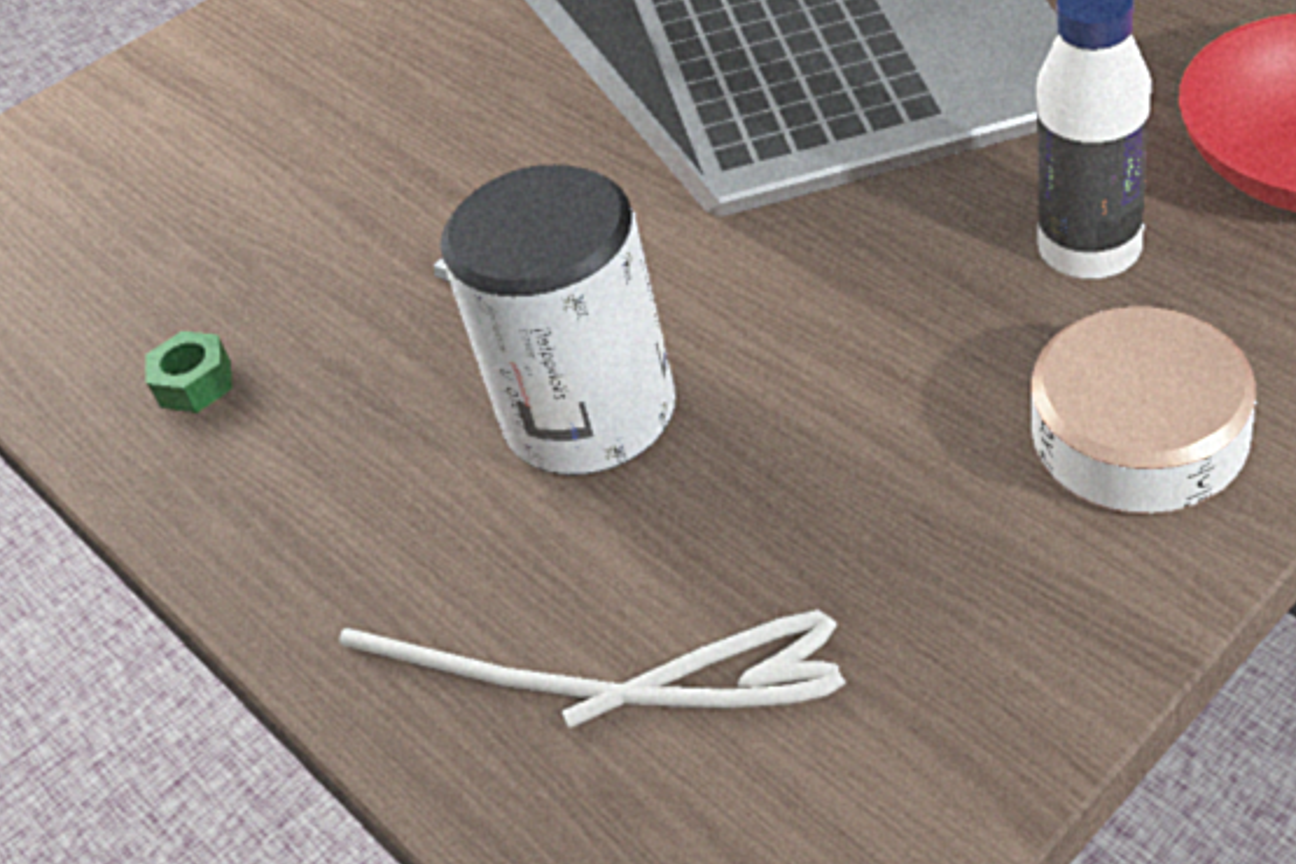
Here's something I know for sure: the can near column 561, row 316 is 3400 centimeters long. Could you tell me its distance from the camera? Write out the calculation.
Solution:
3400 centimeters can't be right, so I'll go by the picture.
Actual span ≈ 12.5 cm
Opposite edges: (521, 168), (596, 469)
Apparent span = √((596 - 521)² + (469 - 168)²) = 310 px
Focal length ≈ 1680 px
Distance from the camera = focal length · actual span / apparent span = 1680 · 12.5 / 310 = 67.7 cm
